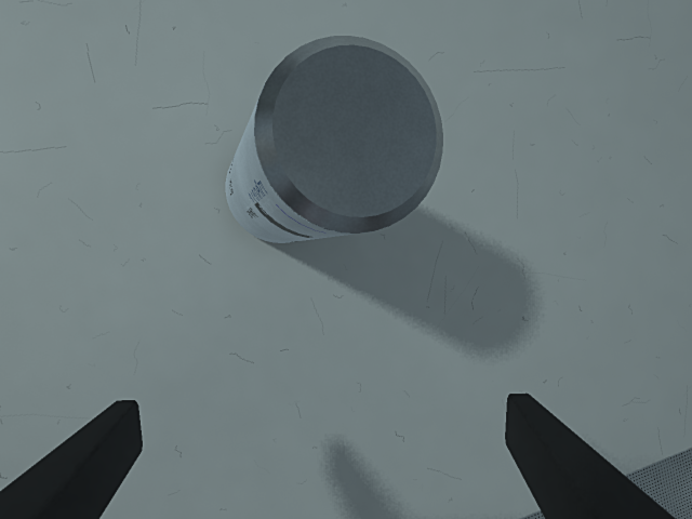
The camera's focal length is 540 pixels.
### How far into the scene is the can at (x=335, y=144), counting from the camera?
14 centimeters.

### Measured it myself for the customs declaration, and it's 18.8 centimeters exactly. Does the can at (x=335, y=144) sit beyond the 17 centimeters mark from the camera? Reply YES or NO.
YES.

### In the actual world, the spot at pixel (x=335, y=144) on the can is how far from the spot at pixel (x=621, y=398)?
37.5 centimeters.

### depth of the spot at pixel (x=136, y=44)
33.8 centimeters.

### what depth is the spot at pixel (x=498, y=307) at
41 centimeters.

